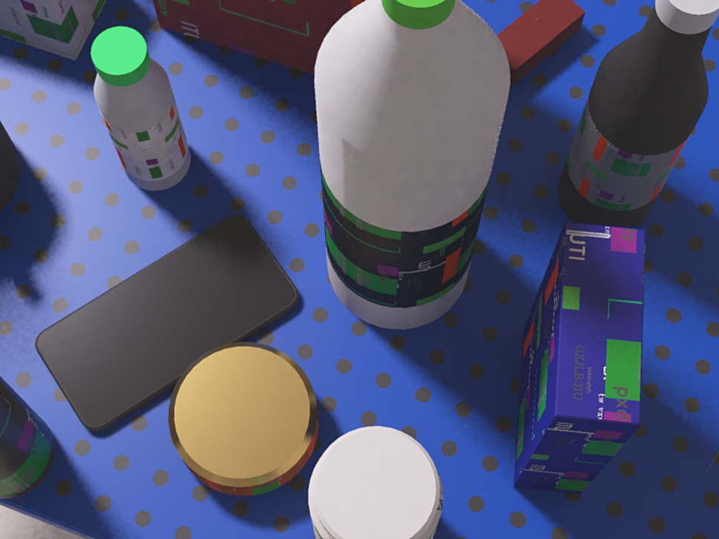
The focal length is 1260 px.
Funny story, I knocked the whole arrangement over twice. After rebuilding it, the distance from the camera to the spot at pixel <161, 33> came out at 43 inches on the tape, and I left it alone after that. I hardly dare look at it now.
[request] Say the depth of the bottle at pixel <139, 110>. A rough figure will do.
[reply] 36 inches
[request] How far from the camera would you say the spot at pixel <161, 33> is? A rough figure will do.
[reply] 43 inches
